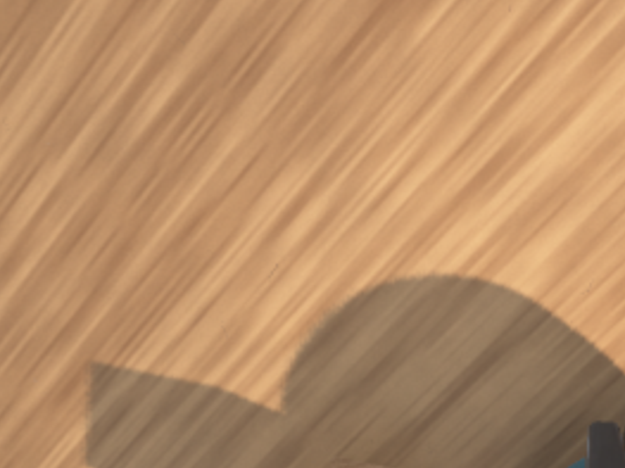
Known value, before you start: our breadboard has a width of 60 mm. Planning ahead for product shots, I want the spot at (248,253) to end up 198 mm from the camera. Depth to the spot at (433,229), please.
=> 280 mm
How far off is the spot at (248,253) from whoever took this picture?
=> 297 mm
